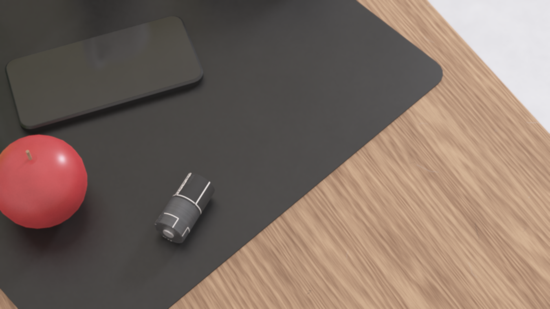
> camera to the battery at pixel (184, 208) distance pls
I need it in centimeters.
78.9 centimetres
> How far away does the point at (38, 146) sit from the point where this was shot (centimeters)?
77.2 centimetres
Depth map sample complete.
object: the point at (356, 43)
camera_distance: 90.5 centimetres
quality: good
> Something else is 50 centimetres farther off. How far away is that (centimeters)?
140.5 centimetres
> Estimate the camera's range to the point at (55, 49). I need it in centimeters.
89.4 centimetres
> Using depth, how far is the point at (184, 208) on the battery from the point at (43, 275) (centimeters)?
12 centimetres
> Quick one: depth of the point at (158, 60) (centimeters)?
88.6 centimetres
